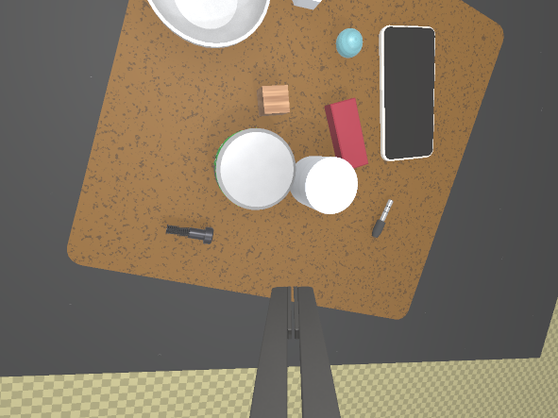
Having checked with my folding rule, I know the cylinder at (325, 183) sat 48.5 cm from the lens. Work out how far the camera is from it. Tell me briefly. 48.5 cm from the camera.
